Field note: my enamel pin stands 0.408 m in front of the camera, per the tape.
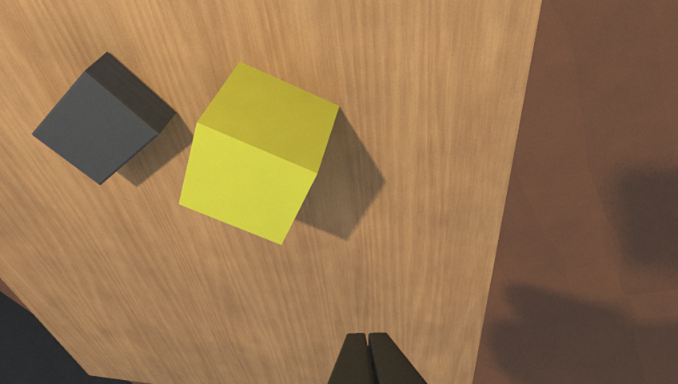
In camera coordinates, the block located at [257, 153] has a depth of 0.195 m.
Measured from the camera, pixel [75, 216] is 0.335 m away.
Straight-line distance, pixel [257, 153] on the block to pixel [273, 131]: 0.014 m.
